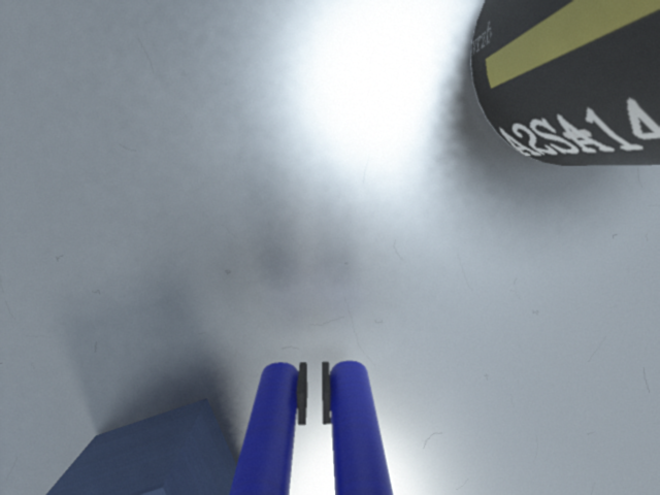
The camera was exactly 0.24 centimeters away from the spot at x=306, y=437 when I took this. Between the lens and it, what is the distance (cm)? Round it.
That 0.24 centimeters doesn't fit this picture. I'd estimate 17 centimeters.
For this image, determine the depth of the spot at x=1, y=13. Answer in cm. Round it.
14 centimeters.
